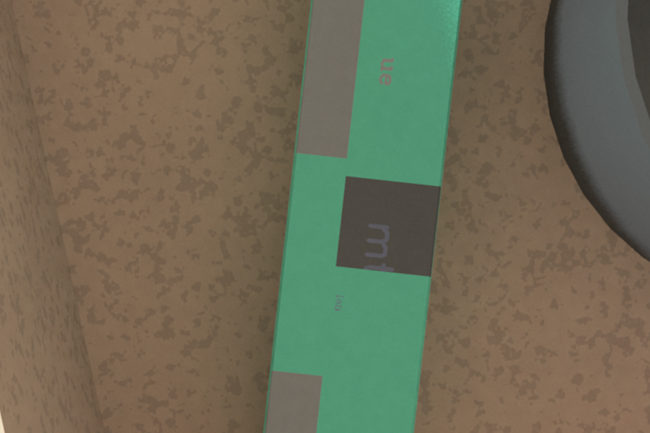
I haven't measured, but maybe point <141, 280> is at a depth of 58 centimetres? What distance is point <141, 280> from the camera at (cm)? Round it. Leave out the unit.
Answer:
38
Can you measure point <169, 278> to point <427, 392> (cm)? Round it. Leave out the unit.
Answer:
9
